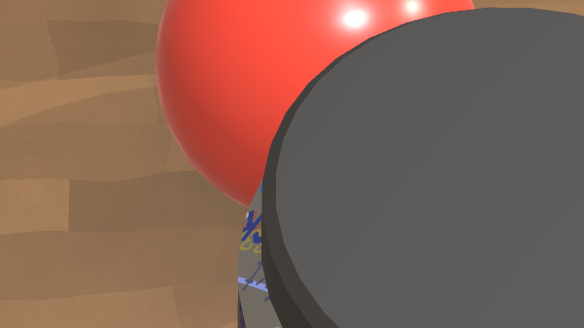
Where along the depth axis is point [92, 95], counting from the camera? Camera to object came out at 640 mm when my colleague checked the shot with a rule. Based on your figure, 640 mm.
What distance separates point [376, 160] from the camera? It's 396 mm away.
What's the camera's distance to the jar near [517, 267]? The camera is 379 mm from the jar near [517, 267].
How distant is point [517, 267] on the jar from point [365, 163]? 40 mm
